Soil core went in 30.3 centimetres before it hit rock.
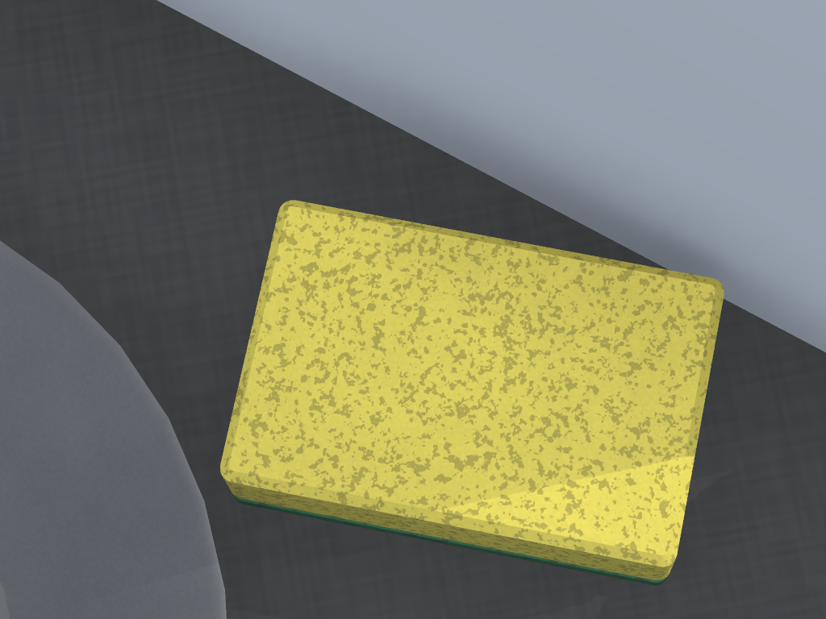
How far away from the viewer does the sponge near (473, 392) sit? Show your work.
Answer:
True size: about 6.4 cm
Opposite edges: (442, 542), (502, 239)
Size in pixels = sqrt((502 - 442)^2 + (542 - 239)^2) = 309 px
Focal length: about 2470 px
Distance from the camera = focal length * true size / size in pixels = 2470 * 6.4 / 309 = 51.2 cm
